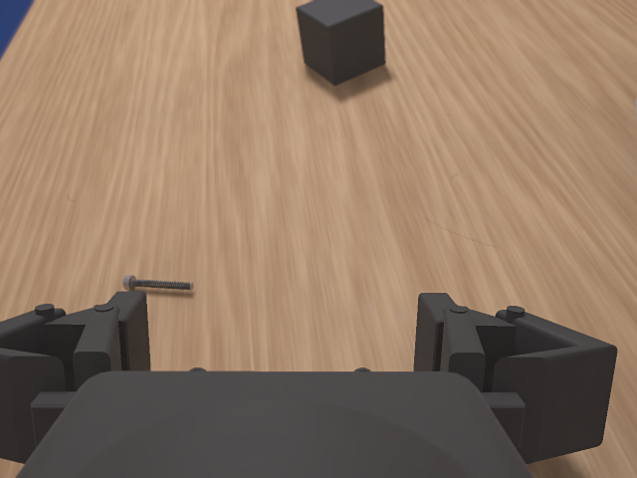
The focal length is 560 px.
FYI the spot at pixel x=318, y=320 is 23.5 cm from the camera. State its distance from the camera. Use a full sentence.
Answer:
Seen from the camera, the spot at pixel x=318, y=320 lies at a depth of 23.5 cm.
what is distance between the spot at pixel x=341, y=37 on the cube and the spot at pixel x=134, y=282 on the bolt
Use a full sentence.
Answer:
The segment joining the spot at pixel x=341, y=37 on the cube and the spot at pixel x=134, y=282 on the bolt has a length of 19.5 cm.
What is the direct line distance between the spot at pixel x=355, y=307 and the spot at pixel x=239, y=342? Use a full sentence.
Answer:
The distance from the spot at pixel x=355, y=307 to the spot at pixel x=239, y=342 is 5.1 cm.
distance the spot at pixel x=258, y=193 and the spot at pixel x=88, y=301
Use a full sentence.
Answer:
A string stretched from the spot at pixel x=258, y=193 to the spot at pixel x=88, y=301 would measure 10 cm.
